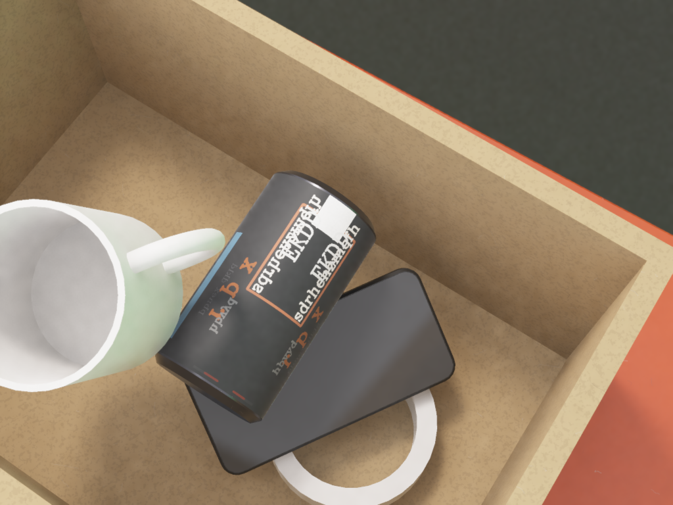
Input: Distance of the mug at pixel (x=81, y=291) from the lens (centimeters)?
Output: 51.3 centimeters
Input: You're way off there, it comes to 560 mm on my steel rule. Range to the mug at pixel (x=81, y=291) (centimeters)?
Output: 56 centimeters
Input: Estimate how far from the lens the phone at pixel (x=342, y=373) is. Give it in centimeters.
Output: 61.9 centimeters
